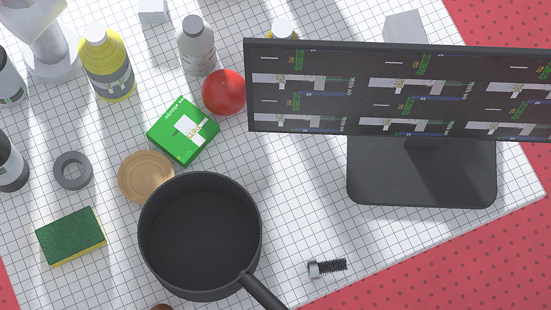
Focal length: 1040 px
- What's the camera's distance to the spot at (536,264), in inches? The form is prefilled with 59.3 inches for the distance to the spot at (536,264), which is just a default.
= 90.4
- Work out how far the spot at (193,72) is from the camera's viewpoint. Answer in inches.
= 61.6
